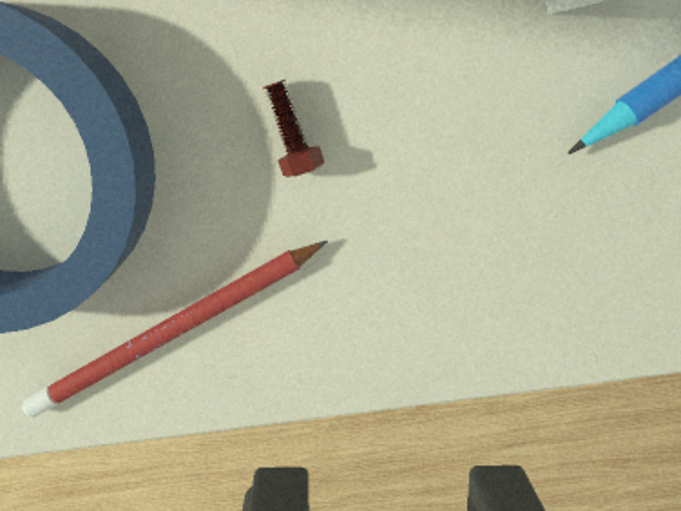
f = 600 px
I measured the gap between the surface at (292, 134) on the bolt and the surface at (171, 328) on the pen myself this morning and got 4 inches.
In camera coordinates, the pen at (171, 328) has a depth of 10 inches.
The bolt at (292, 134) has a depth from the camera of 10 inches.
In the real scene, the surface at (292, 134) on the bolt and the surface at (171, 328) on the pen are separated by 4 inches, point to point.
